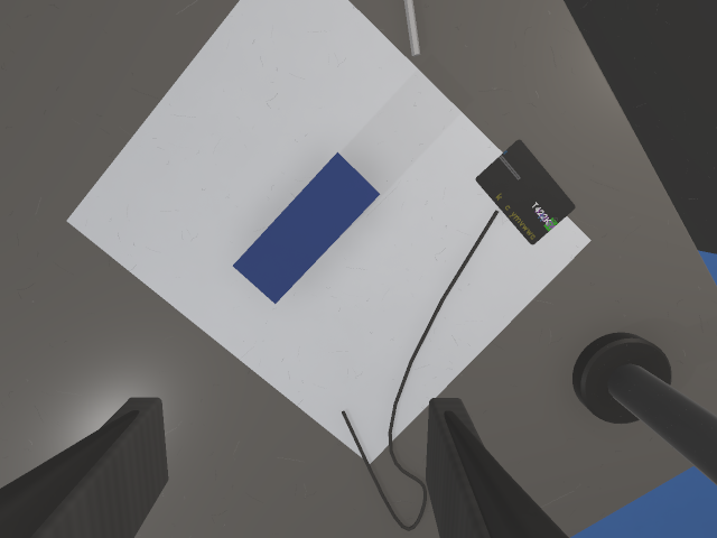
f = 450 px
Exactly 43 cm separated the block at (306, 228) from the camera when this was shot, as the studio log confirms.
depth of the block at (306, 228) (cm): 43
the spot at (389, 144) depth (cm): 49
